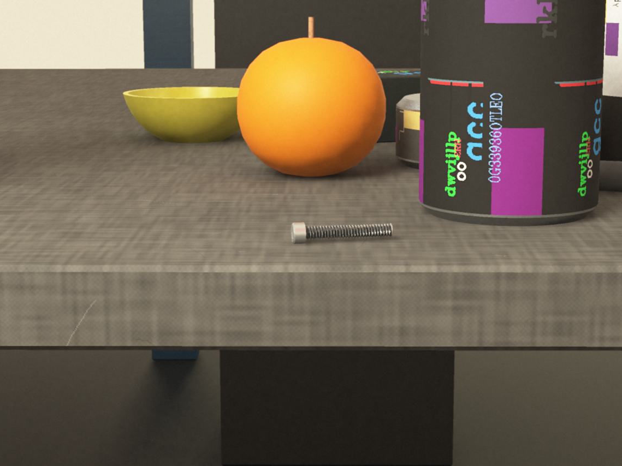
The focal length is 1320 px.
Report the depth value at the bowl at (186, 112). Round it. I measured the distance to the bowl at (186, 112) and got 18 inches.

18 inches.

